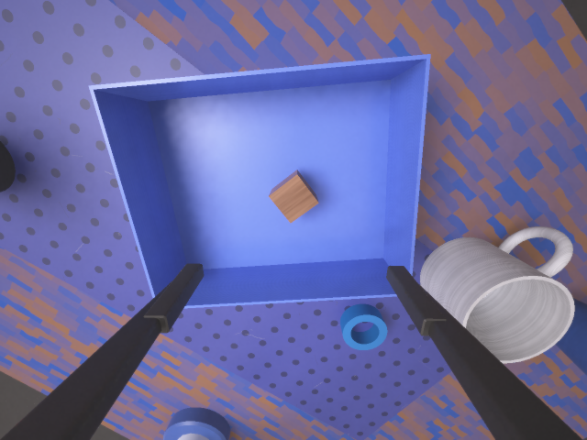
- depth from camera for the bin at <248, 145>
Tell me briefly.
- The scene depth at the bin at <248, 145> is 237 millimeters.
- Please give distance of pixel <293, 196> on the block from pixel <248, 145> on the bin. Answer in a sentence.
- The distance from pixel <293, 196> on the block to pixel <248, 145> on the bin is 68 millimeters.
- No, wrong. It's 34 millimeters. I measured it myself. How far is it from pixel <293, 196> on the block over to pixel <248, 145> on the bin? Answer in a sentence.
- The 3D distance between pixel <293, 196> on the block and pixel <248, 145> on the bin comes to 34 millimeters.
